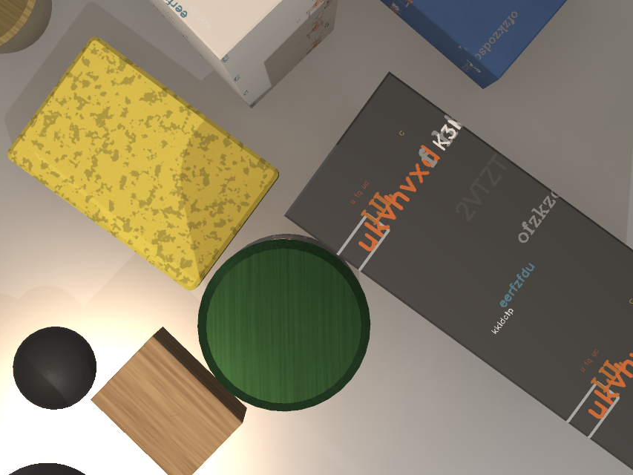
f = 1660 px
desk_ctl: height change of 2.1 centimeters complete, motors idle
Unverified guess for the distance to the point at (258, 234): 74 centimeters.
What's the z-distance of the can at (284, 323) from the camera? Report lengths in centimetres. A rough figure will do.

about 70 centimeters

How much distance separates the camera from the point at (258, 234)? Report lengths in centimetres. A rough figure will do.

about 81 centimeters

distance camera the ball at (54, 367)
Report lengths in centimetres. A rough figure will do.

about 78 centimeters

